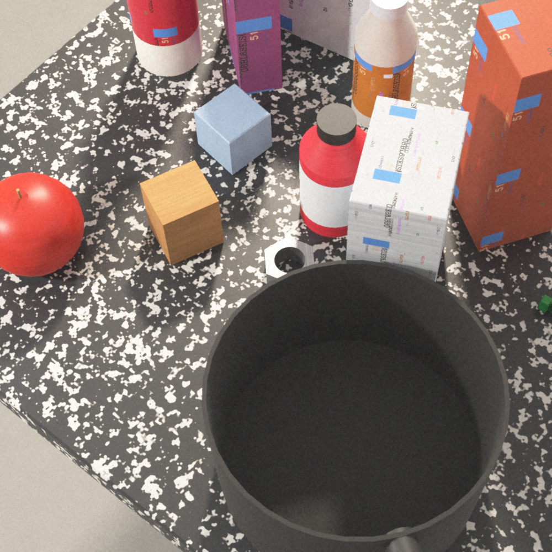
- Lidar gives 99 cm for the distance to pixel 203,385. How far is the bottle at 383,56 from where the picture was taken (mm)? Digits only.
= 1207
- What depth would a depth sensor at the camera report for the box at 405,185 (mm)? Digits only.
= 996
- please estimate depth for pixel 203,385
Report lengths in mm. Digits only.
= 990
